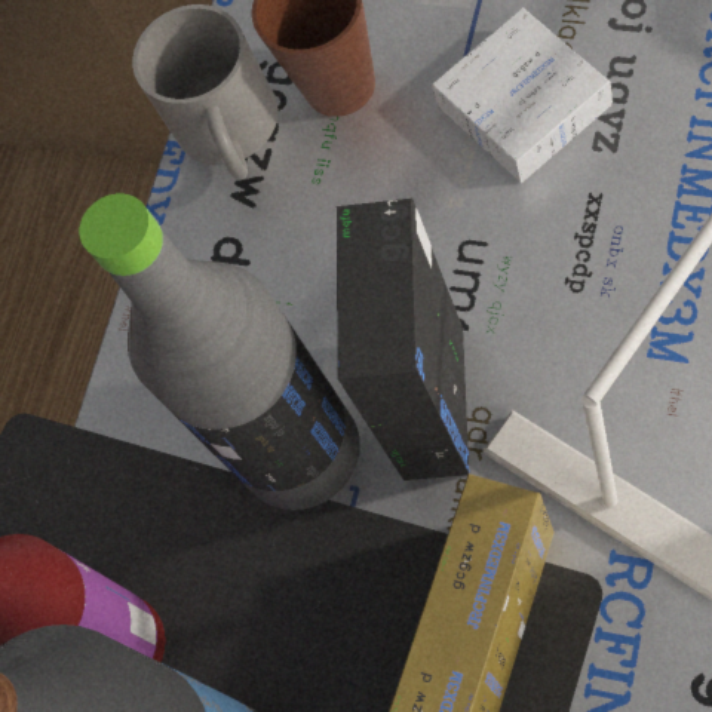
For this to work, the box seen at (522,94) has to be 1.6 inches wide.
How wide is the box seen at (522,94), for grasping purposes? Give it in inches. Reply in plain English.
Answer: Measured across, the box seen at (522,94) comes to 3.4 inches.
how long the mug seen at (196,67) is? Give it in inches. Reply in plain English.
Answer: The true length of the mug seen at (196,67), not its pixel size, is 4 inches.
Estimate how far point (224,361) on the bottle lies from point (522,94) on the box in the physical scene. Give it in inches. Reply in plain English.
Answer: The Euclidean distance from point (522,94) on the box to point (224,361) on the bottle measures 12.9 inches.
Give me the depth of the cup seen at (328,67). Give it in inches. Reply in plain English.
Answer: The cup seen at (328,67) has a depth from the camera of 35 inches.
